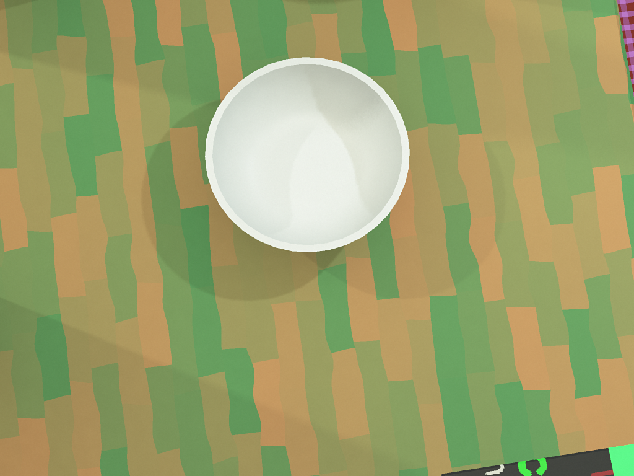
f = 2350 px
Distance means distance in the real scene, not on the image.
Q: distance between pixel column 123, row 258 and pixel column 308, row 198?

Approx. 3.2 inches.

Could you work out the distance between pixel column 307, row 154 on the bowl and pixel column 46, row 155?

Approx. 4.3 inches.

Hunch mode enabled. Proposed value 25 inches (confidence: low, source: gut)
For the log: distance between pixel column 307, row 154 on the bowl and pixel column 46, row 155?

Approx. 4.3 inches.

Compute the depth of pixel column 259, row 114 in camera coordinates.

Approx. 38.6 inches.

